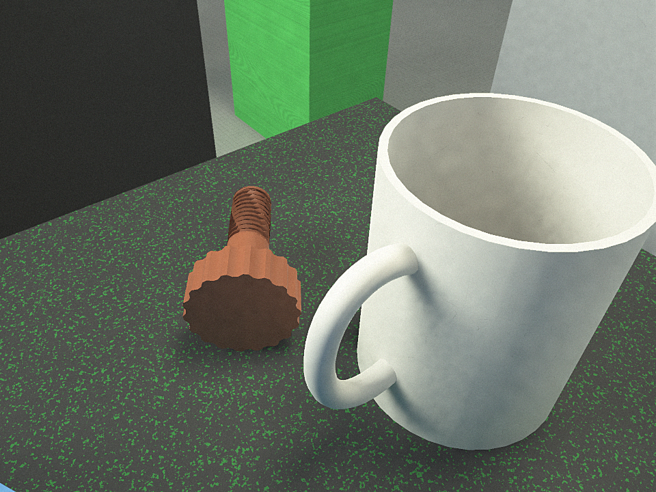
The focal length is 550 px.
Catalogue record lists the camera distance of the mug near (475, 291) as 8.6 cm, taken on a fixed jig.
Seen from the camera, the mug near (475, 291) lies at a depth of 8.6 cm.
